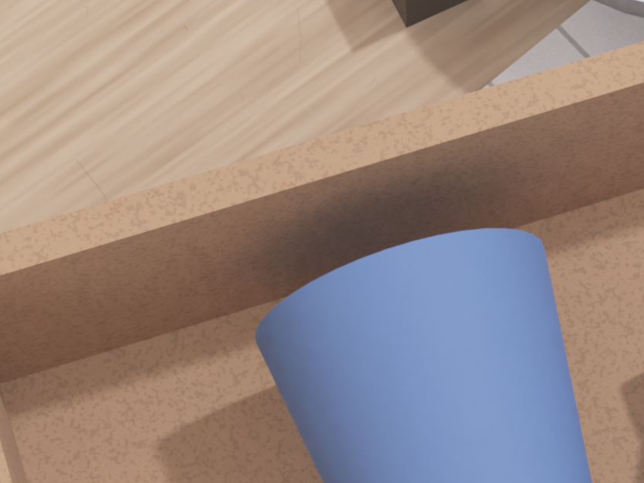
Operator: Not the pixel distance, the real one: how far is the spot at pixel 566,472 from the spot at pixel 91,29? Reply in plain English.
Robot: Straight-line distance, the spot at pixel 566,472 to the spot at pixel 91,29: 0.182 metres.
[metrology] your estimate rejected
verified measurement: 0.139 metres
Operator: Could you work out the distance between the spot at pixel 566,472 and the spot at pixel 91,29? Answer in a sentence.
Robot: The Euclidean distance from the spot at pixel 566,472 to the spot at pixel 91,29 measures 0.139 metres.
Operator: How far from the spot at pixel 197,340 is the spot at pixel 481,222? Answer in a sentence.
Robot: As the crow flies, the spot at pixel 481,222 to the spot at pixel 197,340 is 0.056 metres.
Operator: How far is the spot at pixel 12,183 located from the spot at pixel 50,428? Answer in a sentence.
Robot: A straight line from the spot at pixel 12,183 to the spot at pixel 50,428 would be 0.05 metres long.
